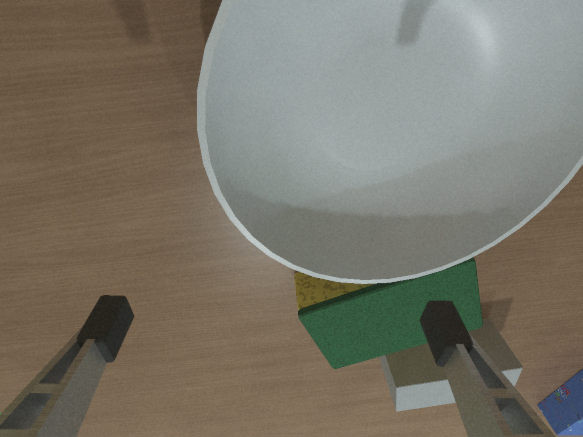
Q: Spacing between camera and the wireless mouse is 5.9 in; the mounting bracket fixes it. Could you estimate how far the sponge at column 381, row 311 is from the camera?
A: About 7.8 in.
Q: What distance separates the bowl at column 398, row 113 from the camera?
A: About 6.3 in.
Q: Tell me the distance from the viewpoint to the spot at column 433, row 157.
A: About 6.9 in.
